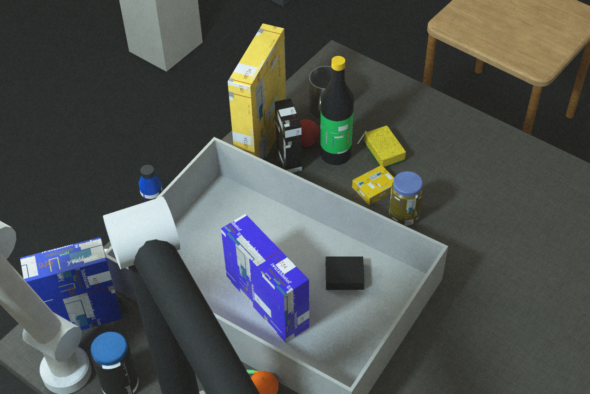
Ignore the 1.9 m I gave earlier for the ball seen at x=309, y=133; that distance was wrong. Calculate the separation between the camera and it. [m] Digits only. 2.3
